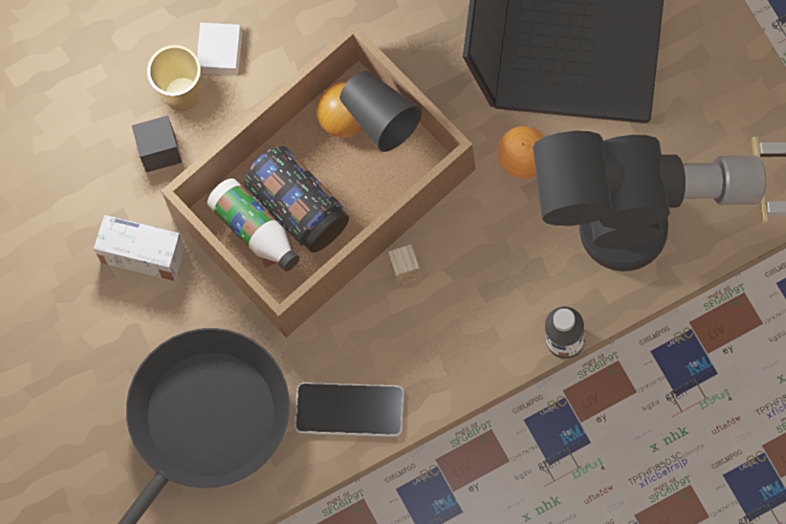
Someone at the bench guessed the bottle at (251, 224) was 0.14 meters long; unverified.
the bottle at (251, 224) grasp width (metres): 0.05
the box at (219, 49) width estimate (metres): 0.06
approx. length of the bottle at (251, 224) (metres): 0.17
